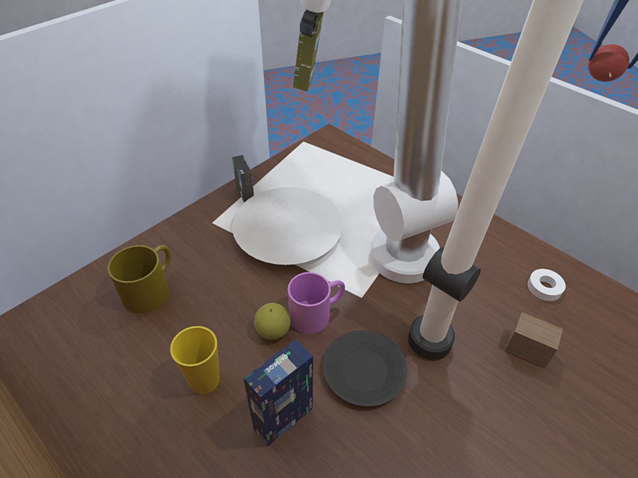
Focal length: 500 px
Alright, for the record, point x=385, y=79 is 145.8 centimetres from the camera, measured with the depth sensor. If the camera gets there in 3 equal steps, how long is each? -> 48.6 centimetres
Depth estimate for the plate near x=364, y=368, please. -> 86.4 centimetres
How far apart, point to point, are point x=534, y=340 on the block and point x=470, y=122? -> 68.5 centimetres
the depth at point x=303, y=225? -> 110.2 centimetres
